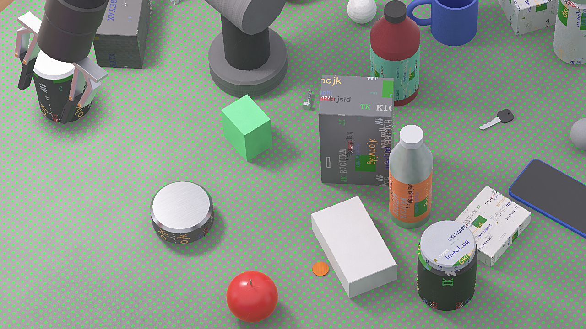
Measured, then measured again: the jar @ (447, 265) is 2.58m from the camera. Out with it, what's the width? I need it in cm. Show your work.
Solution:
Distance from the camera = 258.0 cm, as given
Edge pixels: (417, 264), (476, 266)
Size in the image = sqrt((476 - 417)^2 + (266 - 264)^2) = 59 px
Focal length: about 2020 px
Real size = distance from the camera * size in the image / focal length = 258.0 * 59 / 2020 = 7.5 cm
